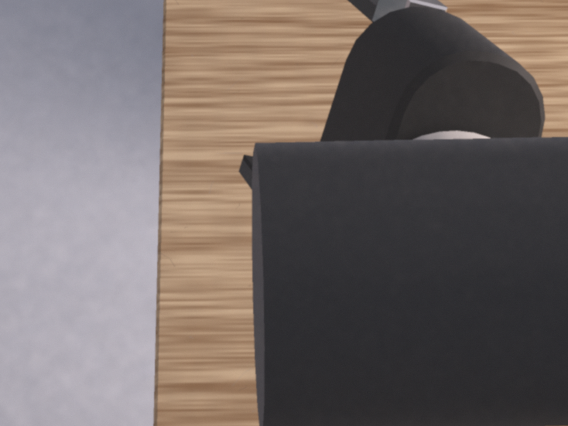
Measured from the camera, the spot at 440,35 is 62.7 centimeters away.
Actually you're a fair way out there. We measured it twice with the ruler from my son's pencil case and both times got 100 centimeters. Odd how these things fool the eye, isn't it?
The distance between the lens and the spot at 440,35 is 100 centimeters.
